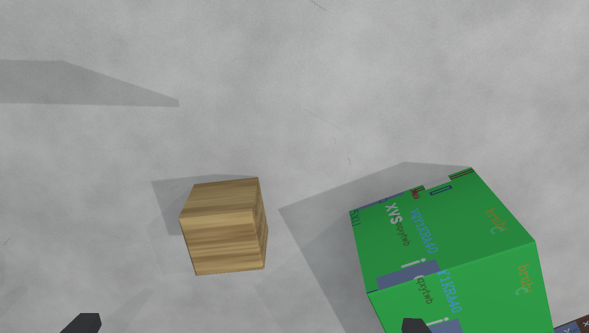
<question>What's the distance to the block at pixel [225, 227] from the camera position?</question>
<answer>Roughly 22.7 cm from the viewpoint.</answer>
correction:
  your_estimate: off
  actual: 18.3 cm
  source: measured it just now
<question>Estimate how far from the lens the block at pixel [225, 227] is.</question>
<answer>No need to estimate: it's 18.3 cm.</answer>
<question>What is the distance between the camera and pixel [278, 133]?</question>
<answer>The camera is 19.9 cm from pixel [278, 133].</answer>
